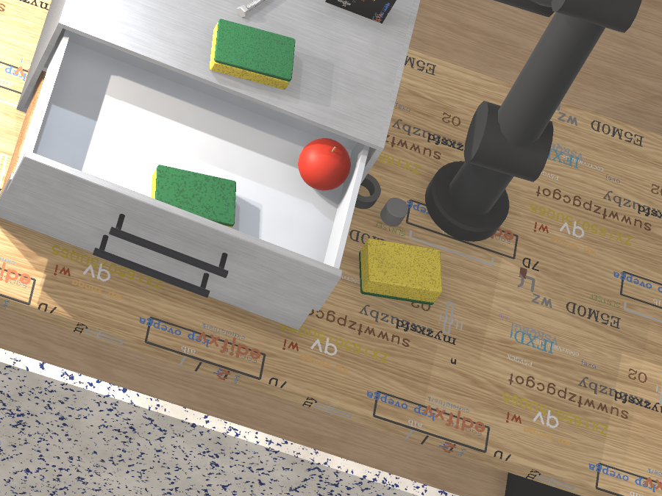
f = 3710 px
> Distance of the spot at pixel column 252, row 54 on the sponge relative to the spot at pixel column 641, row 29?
1.98 meters
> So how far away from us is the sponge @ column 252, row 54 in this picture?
5.11 meters
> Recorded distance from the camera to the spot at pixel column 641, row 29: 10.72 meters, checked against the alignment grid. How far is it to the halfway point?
5.36 meters
